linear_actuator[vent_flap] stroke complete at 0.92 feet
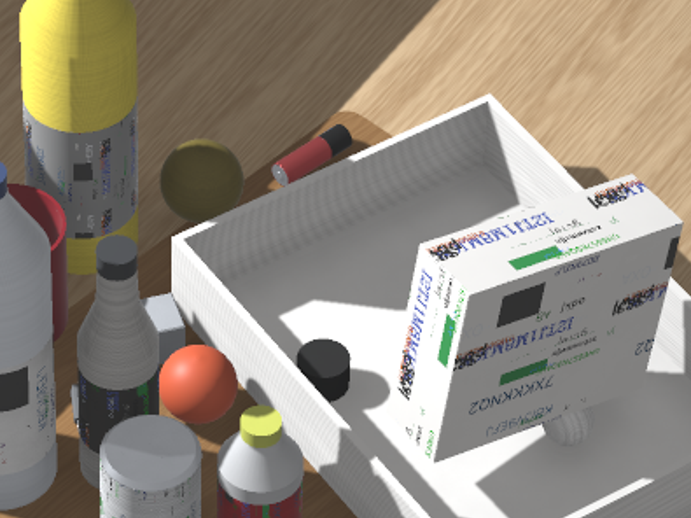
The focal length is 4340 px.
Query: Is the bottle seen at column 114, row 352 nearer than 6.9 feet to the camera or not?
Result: No
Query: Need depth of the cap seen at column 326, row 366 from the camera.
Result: 10.8 feet
